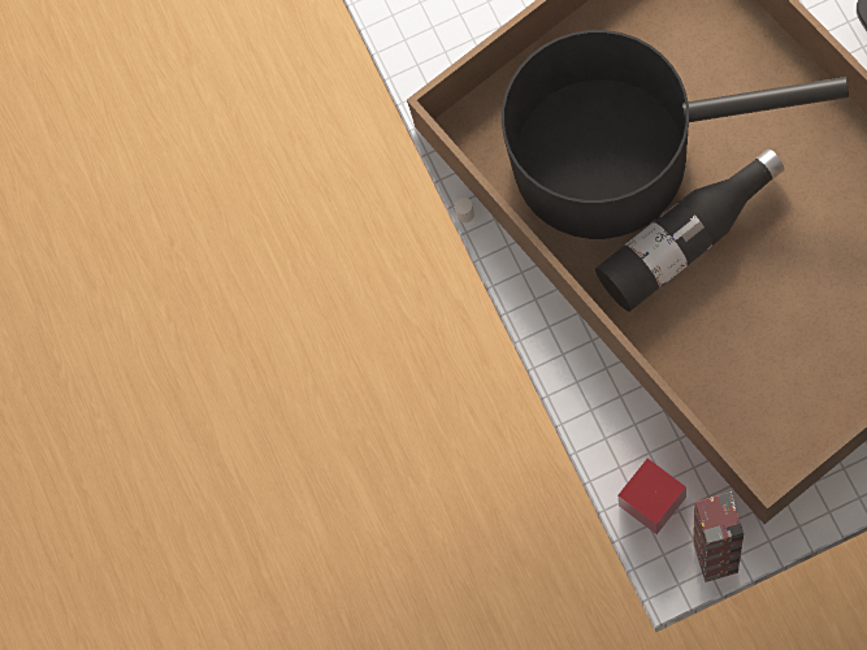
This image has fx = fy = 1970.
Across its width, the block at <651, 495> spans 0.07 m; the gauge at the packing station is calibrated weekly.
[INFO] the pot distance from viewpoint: 2.74 m
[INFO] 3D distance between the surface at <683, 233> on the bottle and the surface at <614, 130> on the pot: 0.21 m
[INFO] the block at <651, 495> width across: 0.07 m
